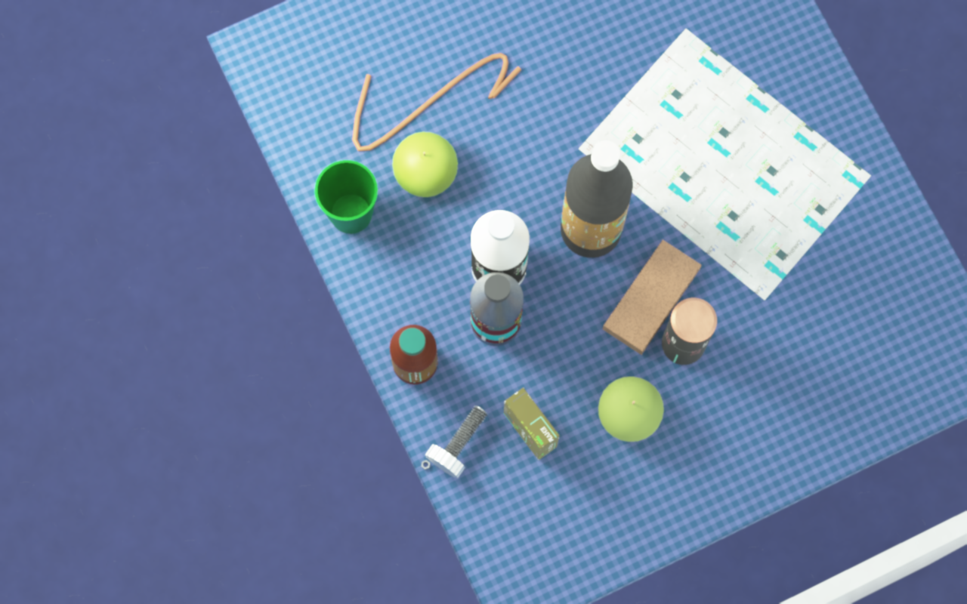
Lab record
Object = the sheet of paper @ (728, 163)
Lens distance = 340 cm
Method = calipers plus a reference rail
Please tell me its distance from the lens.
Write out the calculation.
Distance ≈ 340.0 cm (as stated)
No estimate is needed, so the answer is 340.0 cm.
